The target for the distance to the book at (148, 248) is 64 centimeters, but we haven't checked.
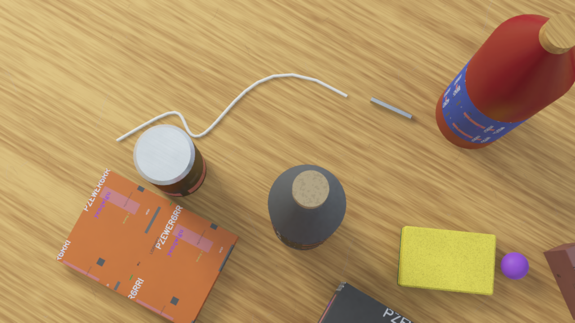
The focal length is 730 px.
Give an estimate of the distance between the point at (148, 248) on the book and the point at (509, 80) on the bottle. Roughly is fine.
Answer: 45 centimeters
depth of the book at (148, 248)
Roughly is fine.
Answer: 87 centimeters
